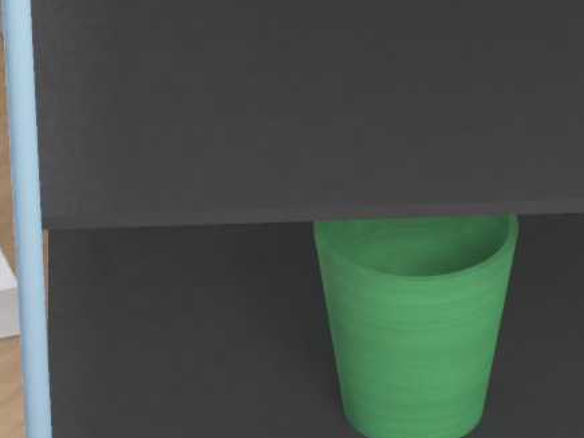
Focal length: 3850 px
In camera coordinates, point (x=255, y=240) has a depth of 1.45 m.
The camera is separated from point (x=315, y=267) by 1.44 m.
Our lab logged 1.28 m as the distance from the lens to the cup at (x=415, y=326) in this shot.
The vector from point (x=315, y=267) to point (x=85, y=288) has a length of 0.08 m.
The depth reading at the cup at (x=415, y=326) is 1.28 m.
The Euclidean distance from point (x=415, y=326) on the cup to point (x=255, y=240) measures 0.16 m.
